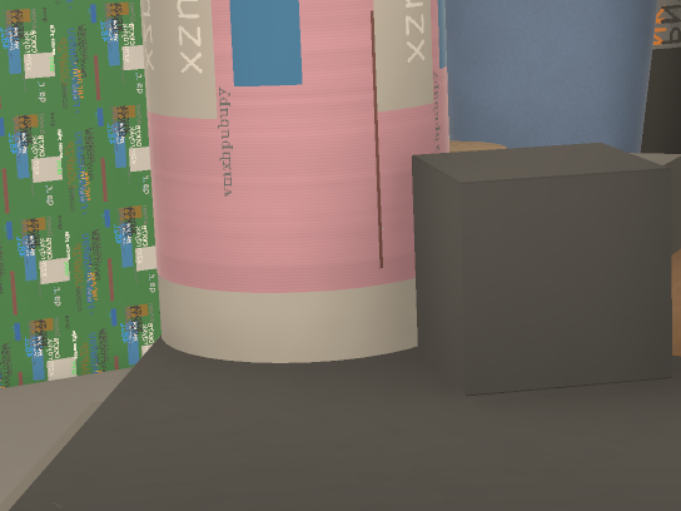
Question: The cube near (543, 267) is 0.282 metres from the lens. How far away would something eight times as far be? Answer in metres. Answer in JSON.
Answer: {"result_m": 2.256}

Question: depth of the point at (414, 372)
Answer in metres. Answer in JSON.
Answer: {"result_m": 0.3}

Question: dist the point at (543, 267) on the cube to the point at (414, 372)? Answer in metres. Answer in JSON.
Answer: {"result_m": 0.032}

